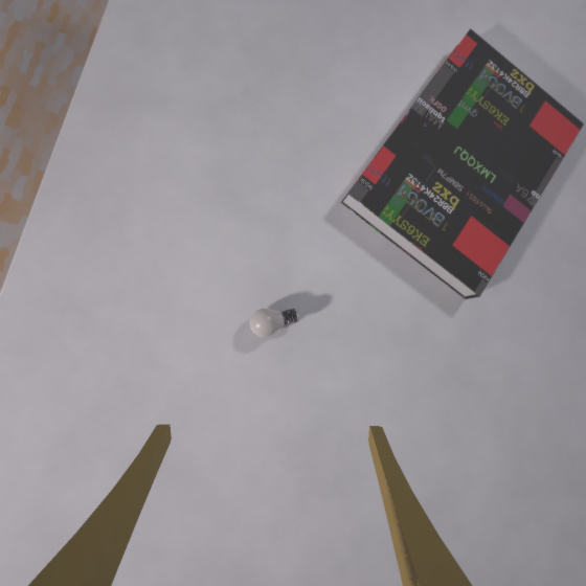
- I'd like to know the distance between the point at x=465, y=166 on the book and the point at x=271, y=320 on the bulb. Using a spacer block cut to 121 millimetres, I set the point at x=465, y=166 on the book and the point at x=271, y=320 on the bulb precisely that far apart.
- 121 millimetres
